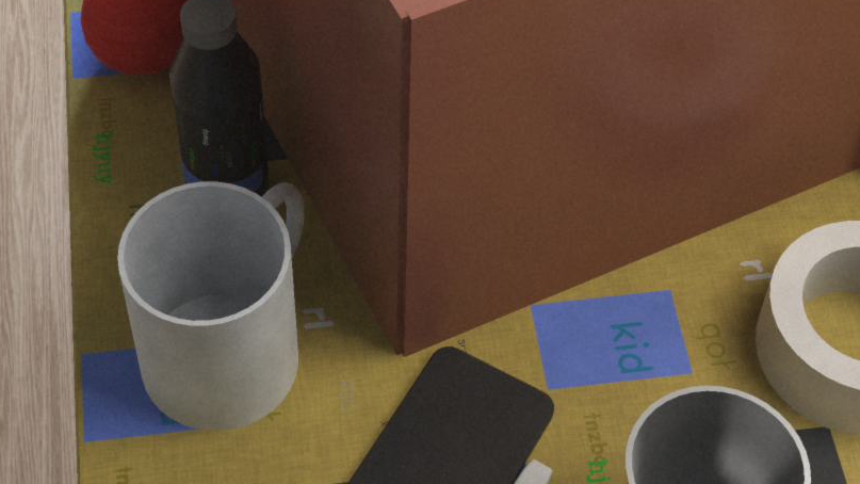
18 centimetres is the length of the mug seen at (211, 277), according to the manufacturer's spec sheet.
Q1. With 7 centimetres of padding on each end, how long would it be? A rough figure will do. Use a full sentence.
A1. That comes to 32 centimetres.

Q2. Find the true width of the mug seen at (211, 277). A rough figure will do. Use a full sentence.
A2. The mug seen at (211, 277) measures 11 centimetres across.

